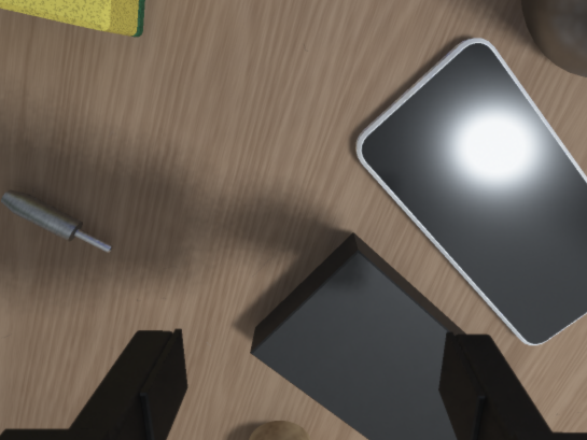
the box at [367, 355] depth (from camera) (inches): 8.3
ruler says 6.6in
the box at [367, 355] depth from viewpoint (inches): 6.6
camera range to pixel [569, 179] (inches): 6.1
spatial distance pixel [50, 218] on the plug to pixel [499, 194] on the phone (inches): 6.6
